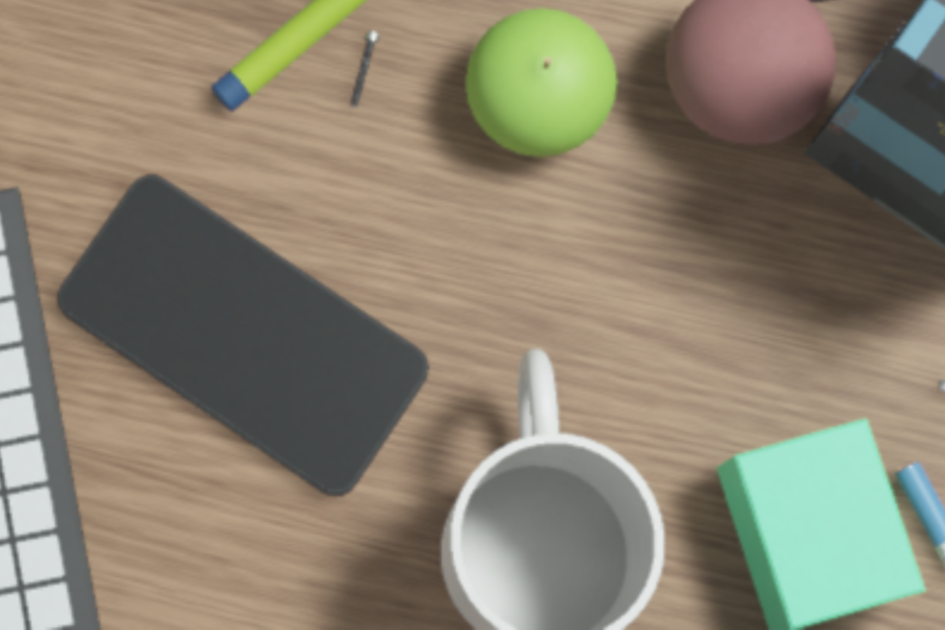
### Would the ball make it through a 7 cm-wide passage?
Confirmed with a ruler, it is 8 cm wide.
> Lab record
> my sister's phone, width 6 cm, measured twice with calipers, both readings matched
no

